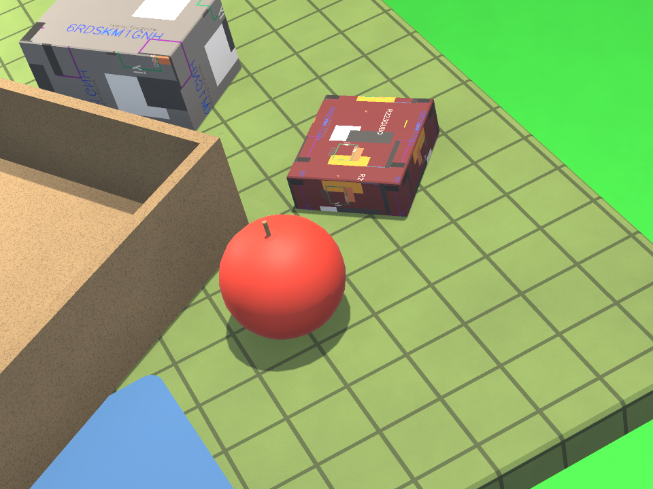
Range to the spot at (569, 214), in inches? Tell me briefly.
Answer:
Its depth is about 29.5 inches.
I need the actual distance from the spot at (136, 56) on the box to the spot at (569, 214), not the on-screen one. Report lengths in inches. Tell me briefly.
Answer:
Close to 11.9 inches.
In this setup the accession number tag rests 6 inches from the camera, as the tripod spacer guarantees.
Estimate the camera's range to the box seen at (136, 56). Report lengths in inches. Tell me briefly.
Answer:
Close to 33.3 inches.
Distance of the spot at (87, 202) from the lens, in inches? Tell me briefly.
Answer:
About 33.1 inches.
